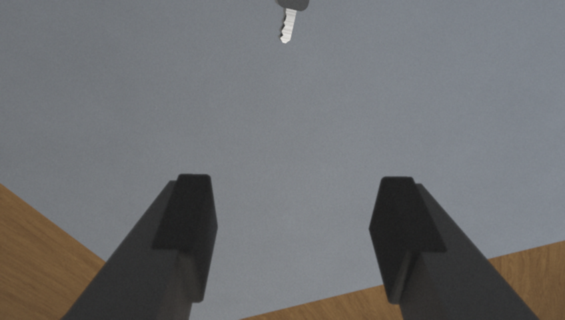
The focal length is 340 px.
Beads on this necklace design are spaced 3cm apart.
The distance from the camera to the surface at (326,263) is 44cm.
